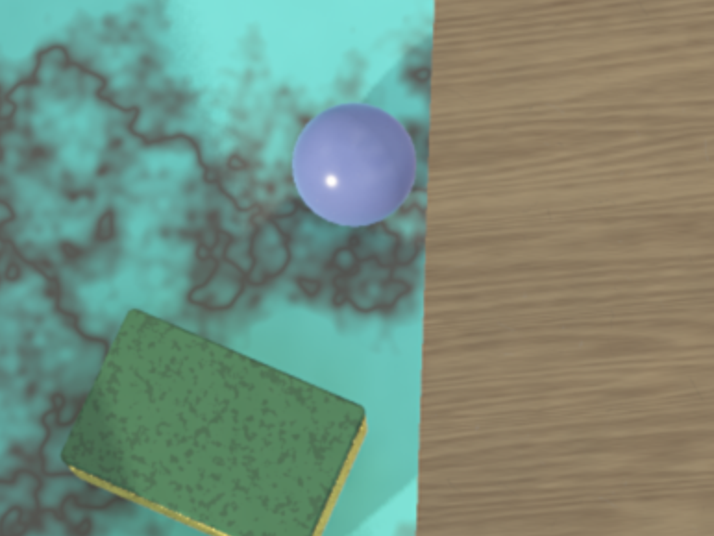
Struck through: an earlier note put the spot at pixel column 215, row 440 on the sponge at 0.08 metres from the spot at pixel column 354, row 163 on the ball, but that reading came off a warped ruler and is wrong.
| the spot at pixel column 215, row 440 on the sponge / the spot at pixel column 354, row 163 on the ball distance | 0.1 metres. |
